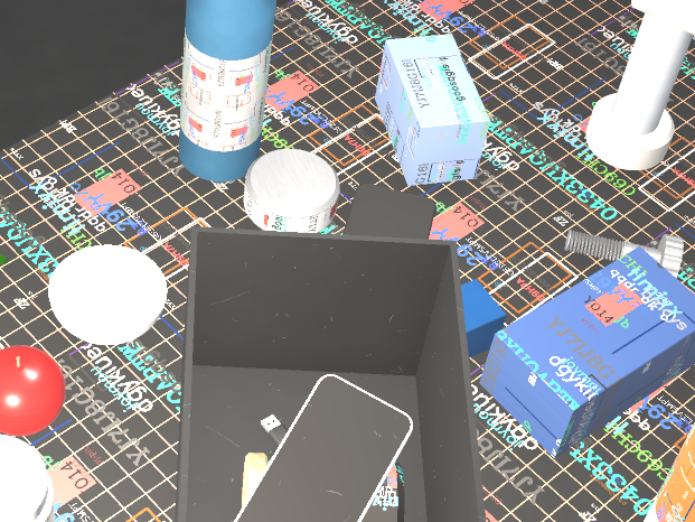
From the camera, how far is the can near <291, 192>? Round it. The can near <291, 192> sits about 136 centimetres away.
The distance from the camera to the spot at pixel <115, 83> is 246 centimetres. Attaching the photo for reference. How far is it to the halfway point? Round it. It works out to 123 centimetres.
